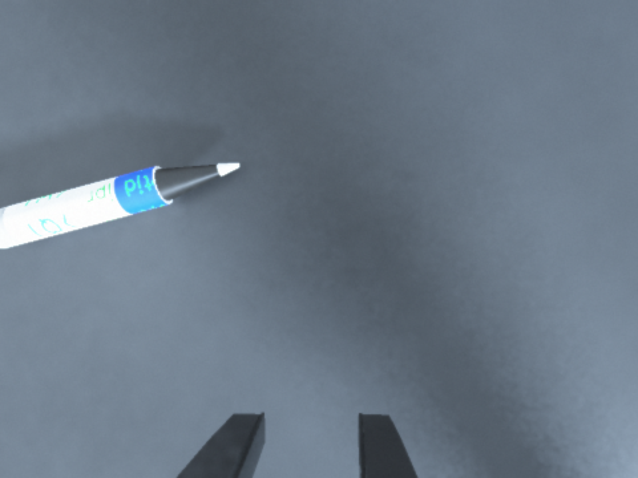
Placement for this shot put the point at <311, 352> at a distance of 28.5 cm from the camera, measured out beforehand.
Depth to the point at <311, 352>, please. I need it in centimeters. 28.5cm
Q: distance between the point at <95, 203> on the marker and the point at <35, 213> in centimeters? Approx. 3.7cm
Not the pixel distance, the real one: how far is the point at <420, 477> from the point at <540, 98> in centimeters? Approx. 26.7cm
